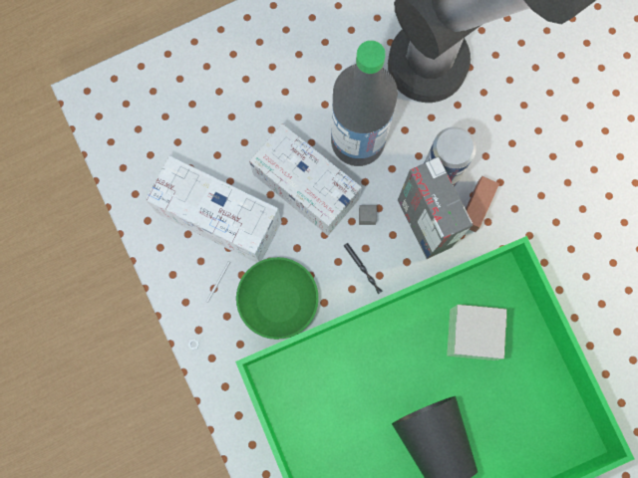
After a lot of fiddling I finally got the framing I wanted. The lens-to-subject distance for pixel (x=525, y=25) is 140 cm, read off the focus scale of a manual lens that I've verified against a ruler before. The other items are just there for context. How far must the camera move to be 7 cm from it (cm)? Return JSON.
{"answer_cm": 133}

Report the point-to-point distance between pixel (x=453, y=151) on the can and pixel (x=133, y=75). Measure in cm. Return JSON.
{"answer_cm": 55.8}

